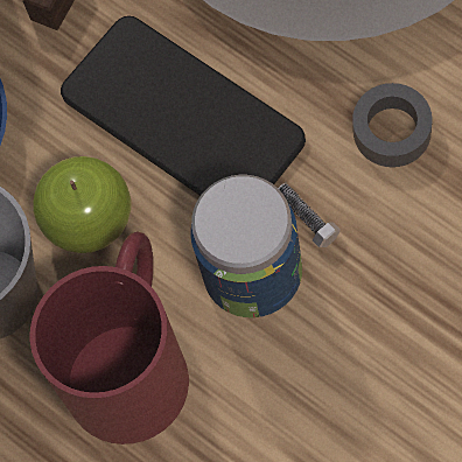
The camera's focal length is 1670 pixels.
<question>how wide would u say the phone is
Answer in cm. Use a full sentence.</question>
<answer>Measured across, the phone comes to 7.5 centimeters.</answer>
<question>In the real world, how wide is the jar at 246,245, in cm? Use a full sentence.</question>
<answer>The width across the jar at 246,245 works out to 6 centimeters.</answer>
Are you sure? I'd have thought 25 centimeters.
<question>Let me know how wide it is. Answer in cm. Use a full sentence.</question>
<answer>The width across the jar at 246,245 works out to 6 centimeters.</answer>
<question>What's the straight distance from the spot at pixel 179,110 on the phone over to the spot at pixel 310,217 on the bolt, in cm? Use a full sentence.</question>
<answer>Taking depth into account, the spot at pixel 179,110 on the phone and the spot at pixel 310,217 on the bolt are 11.5 centimeters apart.</answer>
